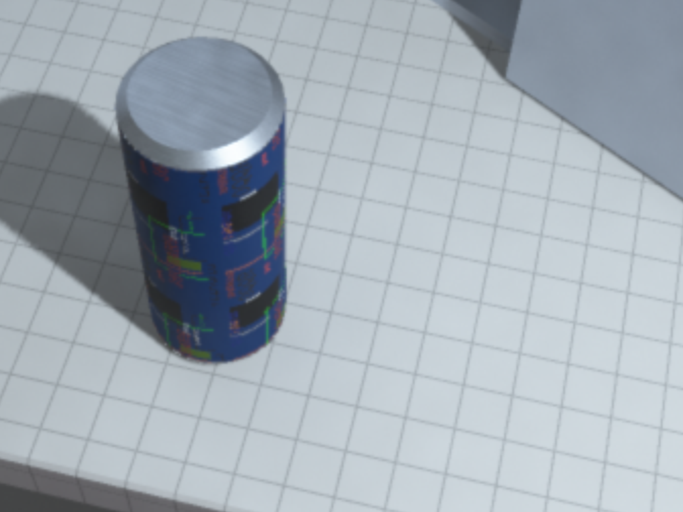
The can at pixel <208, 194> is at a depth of 412 mm.
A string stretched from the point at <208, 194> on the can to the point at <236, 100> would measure 30 mm.
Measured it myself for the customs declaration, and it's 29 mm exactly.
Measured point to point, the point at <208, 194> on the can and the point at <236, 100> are 29 mm apart.
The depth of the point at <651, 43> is 491 mm.
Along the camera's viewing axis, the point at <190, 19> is 582 mm out.
